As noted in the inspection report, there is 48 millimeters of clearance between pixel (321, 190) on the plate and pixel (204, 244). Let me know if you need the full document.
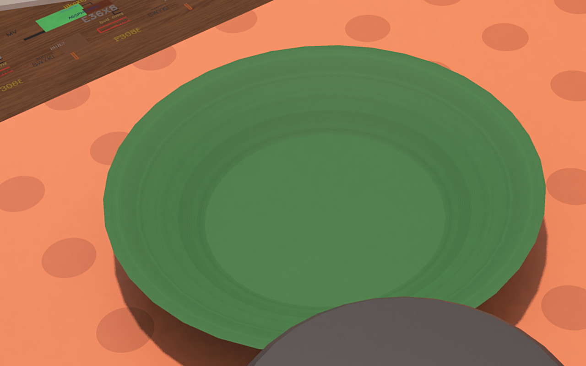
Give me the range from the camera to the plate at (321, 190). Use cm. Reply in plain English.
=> The depth is 43.3 centimetres.
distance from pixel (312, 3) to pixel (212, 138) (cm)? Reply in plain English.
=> It comes to 10.5 centimetres.
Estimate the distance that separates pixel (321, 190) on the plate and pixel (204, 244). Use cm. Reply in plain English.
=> The stated value is 4.8 centimetres.
